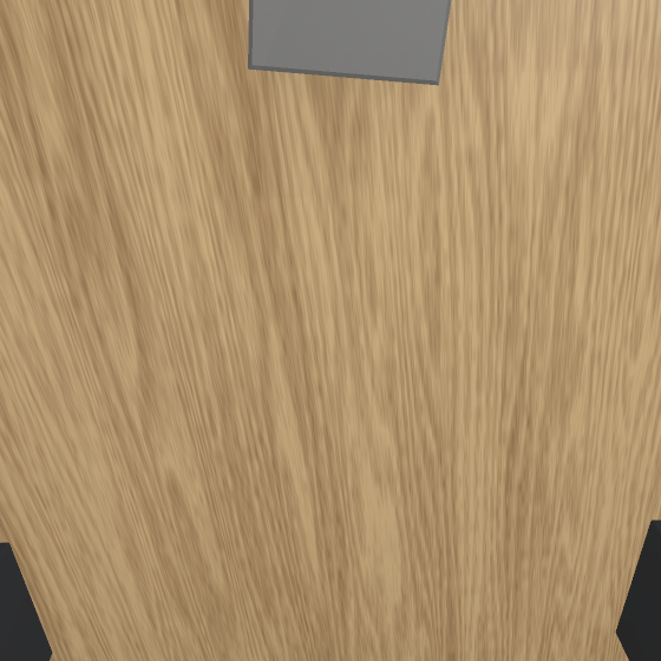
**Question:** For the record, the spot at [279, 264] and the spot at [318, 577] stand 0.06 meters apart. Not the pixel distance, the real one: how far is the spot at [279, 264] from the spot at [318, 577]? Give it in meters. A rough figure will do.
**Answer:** 0.06

